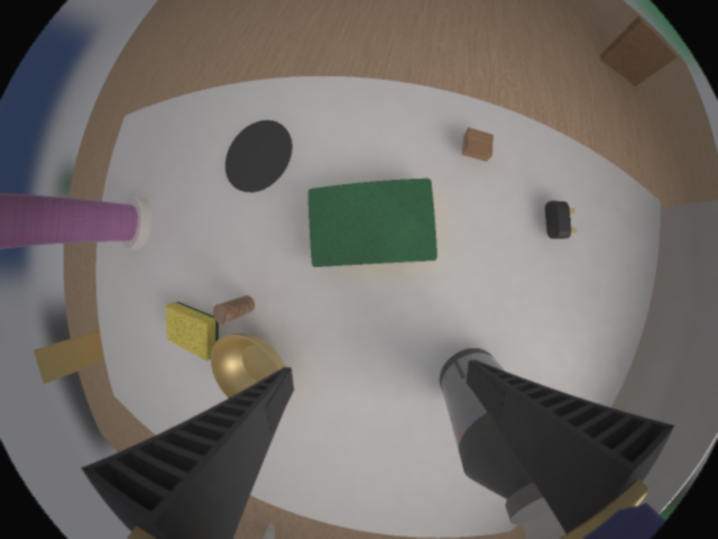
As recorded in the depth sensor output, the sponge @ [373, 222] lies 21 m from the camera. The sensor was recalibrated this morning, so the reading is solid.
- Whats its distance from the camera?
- I think there's been a mix-up: it looks like 21.4 centimeters, not 21 m.
